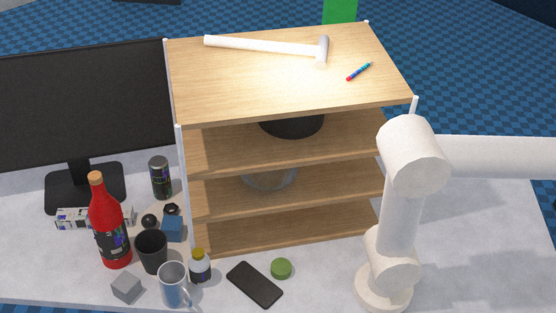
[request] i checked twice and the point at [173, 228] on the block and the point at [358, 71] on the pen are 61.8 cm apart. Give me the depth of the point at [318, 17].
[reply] 409.7 cm
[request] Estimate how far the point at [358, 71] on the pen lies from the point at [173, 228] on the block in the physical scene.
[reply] 61.8 cm
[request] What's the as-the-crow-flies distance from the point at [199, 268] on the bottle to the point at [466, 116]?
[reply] 245 cm
